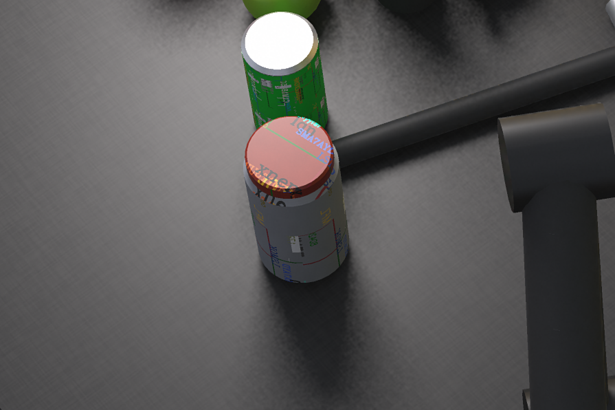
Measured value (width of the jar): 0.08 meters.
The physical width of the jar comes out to 0.08 meters.
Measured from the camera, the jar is 2.25 meters away.
